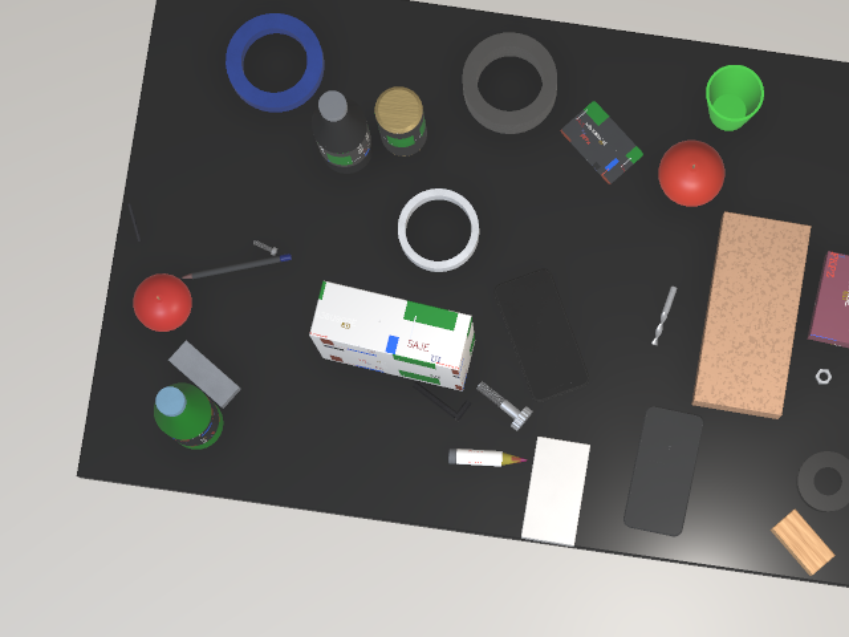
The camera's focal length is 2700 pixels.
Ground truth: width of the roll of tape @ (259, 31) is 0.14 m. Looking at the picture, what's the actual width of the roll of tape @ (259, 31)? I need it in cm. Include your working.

Physical span = 14.0 cm, as given
So the width is 14.0 cm.
